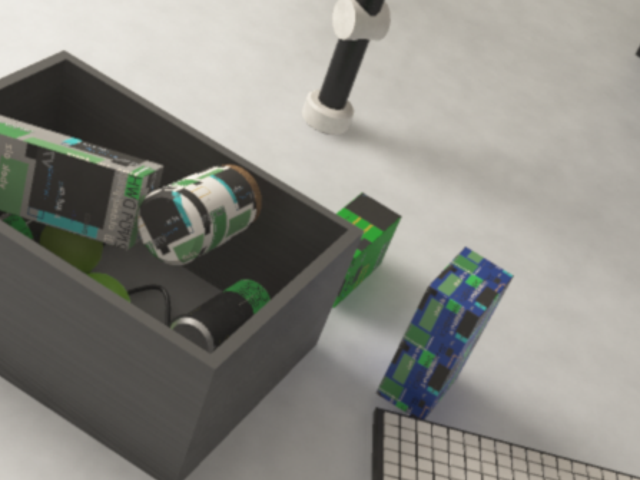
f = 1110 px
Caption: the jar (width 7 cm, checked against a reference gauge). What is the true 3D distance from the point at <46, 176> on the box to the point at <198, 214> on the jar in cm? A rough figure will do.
16 cm.
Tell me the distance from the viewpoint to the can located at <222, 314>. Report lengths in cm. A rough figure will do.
113 cm.
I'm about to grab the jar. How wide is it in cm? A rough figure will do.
7 cm.
